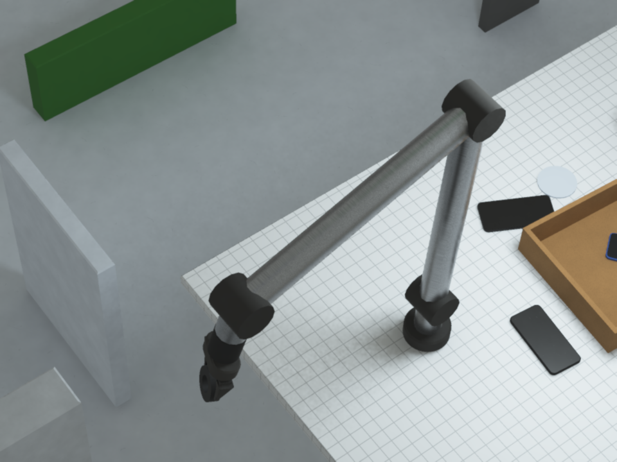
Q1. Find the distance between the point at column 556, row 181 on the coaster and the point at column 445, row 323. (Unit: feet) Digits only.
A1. 1.5

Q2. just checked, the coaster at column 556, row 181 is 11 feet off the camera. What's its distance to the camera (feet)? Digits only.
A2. 11

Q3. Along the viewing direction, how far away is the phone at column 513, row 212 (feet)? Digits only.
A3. 10.8

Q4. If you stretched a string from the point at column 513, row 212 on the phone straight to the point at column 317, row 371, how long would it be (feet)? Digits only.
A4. 1.9

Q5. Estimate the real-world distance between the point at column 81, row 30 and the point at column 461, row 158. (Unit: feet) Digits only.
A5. 6.9

